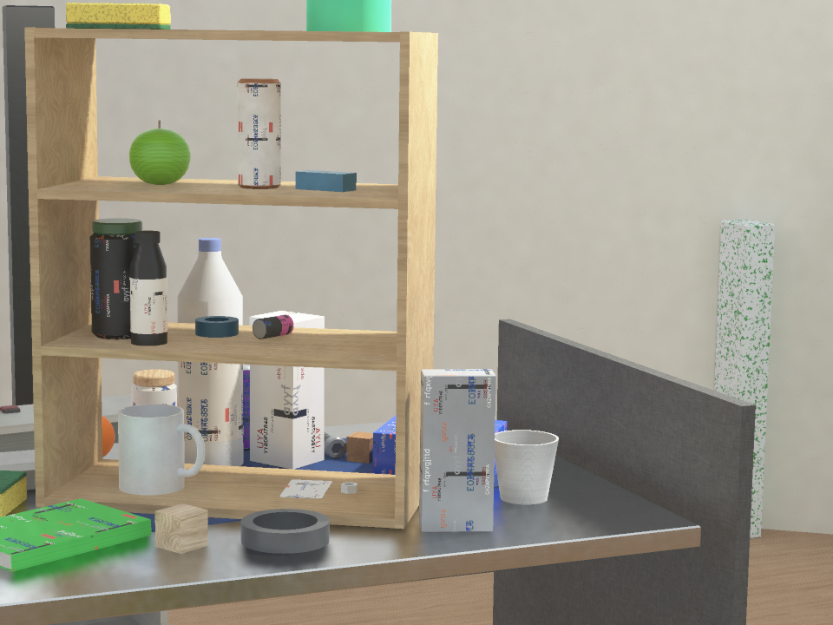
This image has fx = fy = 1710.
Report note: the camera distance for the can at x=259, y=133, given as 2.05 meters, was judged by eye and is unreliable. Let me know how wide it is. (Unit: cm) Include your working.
Depth ≈ 209.6 cm
Opposite edges: (238, 133), (279, 133)
Apparent size = 279 − 238 = 41 px
True size = depth × apparent size ÷ focal length = 209.6 × 41 ÷ 1710 = 5.0 cm
